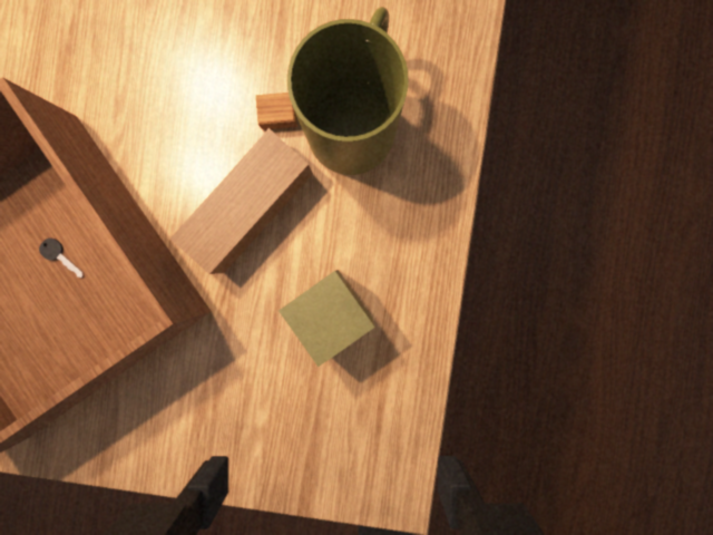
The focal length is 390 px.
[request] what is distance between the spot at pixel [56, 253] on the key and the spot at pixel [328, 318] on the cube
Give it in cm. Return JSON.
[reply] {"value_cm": 28.4}
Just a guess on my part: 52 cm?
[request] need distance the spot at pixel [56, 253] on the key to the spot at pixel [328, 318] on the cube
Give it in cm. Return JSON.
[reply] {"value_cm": 28.4}
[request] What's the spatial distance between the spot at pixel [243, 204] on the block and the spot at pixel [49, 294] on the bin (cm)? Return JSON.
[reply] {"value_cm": 22.5}
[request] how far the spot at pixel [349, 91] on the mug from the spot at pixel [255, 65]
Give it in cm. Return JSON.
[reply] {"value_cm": 9.8}
